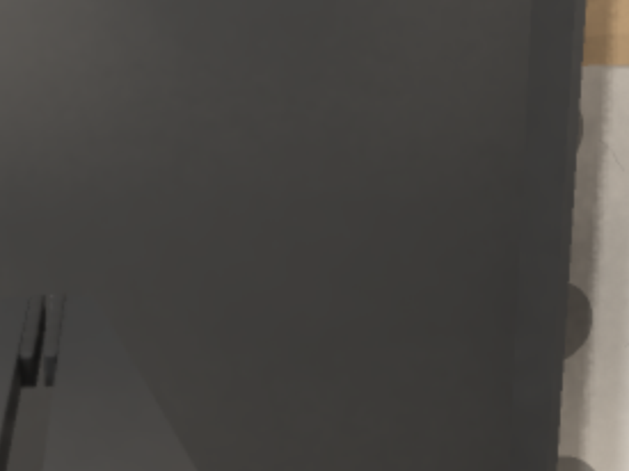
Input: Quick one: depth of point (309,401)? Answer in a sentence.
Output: The camera depth at point (309,401) is 259 mm.
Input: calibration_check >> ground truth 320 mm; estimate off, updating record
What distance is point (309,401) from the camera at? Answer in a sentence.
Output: Point (309,401) sits 320 mm from the camera.
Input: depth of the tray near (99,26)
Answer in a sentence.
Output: The camera is separated from the tray near (99,26) by 263 mm.
